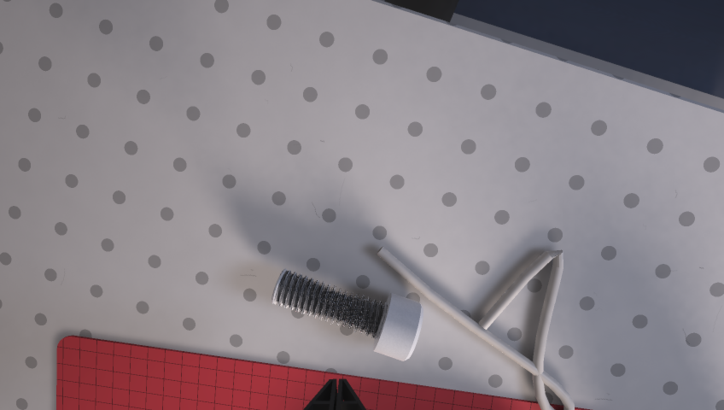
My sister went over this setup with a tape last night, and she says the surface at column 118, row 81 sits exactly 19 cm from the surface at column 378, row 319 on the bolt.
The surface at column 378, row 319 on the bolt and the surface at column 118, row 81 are 19 cm apart.
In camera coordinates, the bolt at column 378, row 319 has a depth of 21 cm.
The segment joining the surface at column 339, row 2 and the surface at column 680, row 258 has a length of 22 cm.
